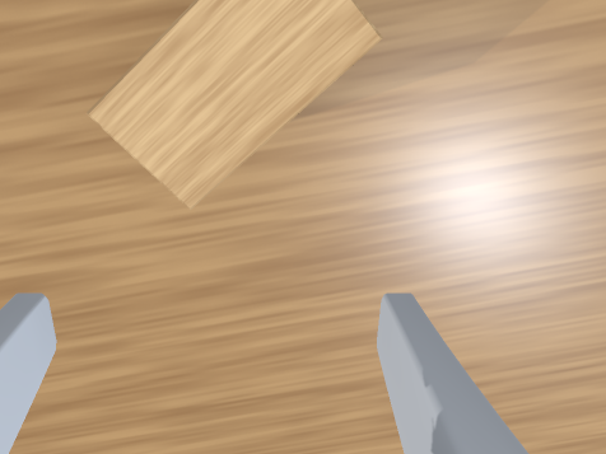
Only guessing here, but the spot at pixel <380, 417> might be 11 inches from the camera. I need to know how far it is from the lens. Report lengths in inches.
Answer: 12.9
